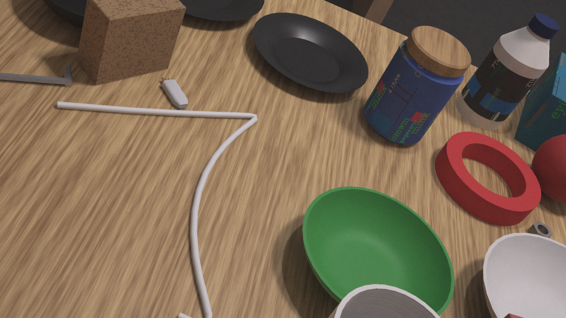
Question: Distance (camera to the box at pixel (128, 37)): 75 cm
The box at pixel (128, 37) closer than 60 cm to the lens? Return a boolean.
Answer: False

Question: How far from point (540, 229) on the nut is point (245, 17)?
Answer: Approx. 53 cm.

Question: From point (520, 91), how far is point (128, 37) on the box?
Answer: Approx. 59 cm.

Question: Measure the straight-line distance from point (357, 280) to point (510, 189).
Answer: Approx. 36 cm.

